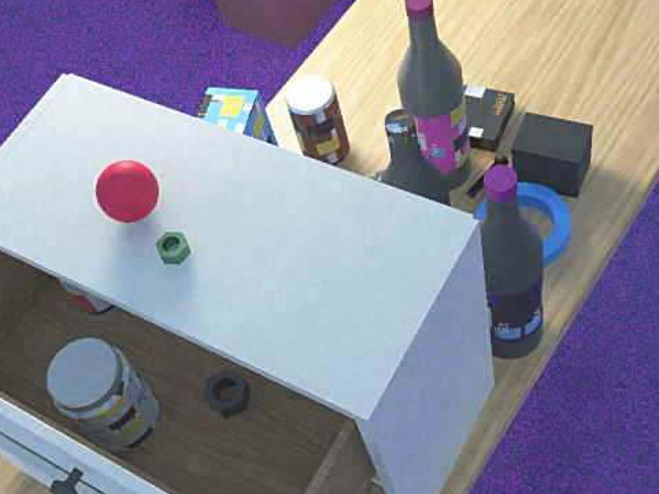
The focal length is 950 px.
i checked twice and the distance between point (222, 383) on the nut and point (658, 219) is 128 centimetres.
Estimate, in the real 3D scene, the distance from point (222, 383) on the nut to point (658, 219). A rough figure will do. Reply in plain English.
The answer is 128 centimetres.
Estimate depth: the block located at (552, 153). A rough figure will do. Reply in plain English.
The depth is 115 centimetres.
